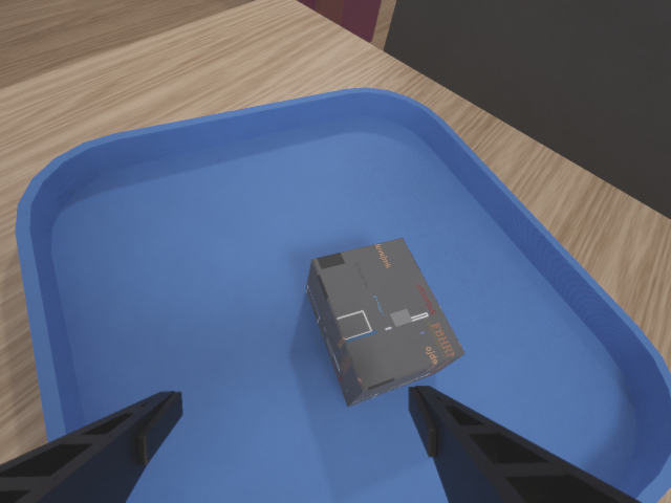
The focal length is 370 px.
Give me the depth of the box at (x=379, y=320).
15.9 centimeters
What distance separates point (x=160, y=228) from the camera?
20.5 centimeters
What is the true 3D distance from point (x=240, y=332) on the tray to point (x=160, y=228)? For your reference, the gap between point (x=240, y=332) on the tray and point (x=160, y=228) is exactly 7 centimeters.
7 centimeters
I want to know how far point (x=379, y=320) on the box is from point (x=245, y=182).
11.7 centimeters
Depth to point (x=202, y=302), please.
17 centimeters
